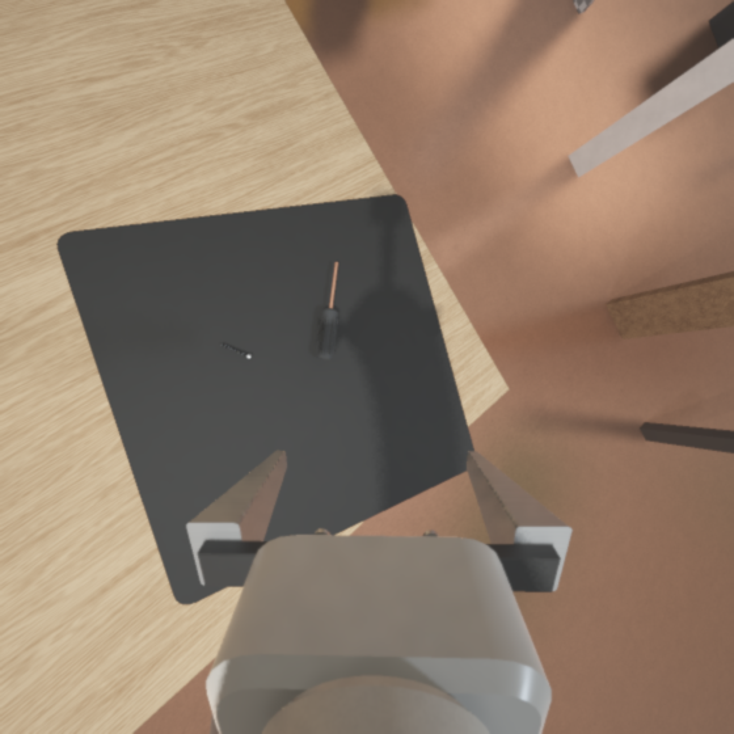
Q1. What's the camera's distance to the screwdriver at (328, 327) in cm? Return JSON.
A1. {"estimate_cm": 38.2}

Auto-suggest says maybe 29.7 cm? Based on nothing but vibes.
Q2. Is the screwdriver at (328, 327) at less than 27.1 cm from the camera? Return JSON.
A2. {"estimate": false}

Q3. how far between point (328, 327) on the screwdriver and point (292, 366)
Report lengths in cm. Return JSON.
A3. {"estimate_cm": 6.2}

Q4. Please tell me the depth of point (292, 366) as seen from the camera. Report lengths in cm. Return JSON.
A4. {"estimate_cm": 38.5}

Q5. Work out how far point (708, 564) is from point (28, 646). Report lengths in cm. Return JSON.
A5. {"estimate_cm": 257}

